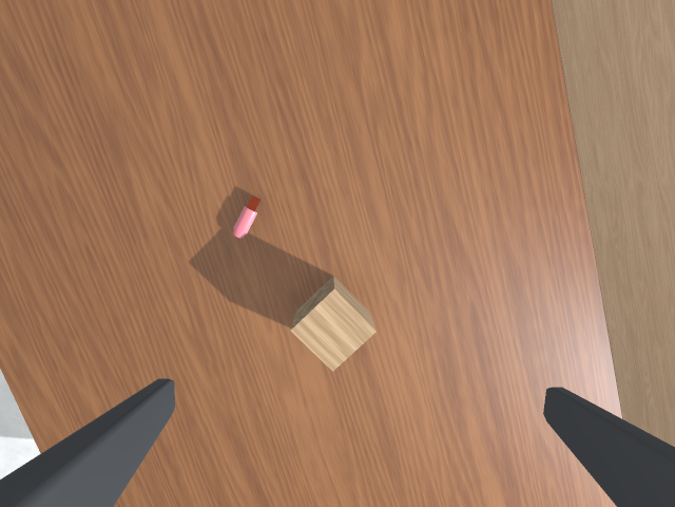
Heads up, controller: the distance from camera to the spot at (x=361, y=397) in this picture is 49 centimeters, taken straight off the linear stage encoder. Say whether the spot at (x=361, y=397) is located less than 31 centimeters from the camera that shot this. no
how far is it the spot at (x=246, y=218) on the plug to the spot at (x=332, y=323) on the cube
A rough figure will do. Straight line: 17 centimeters.
